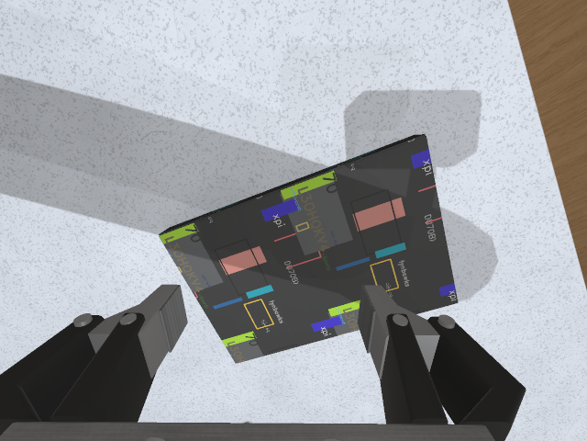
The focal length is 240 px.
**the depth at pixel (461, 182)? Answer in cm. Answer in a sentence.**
The camera is 16.8 centimetres from pixel (461, 182).

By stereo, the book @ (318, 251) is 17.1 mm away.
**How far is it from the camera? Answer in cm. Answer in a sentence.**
That 17.1 mm doesn't fit this picture. I'd estimate 17.1 centimetres.

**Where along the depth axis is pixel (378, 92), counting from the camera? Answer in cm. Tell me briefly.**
Approximately 15.1 centimetres.

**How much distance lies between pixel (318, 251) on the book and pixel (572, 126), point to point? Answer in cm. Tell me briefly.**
approx 105.4 centimetres

